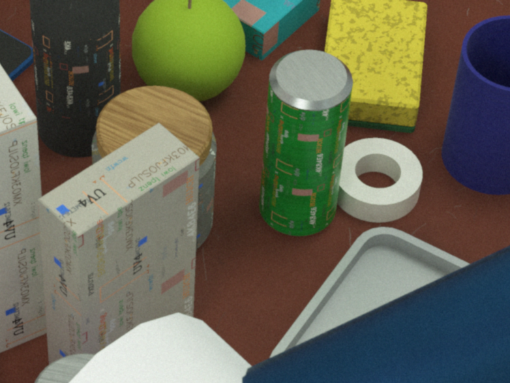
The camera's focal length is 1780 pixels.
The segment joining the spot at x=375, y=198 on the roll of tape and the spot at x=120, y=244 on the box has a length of 25.5 centimetres.
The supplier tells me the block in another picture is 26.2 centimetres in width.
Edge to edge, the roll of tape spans 5.5 centimetres.
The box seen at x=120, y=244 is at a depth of 103 centimetres.
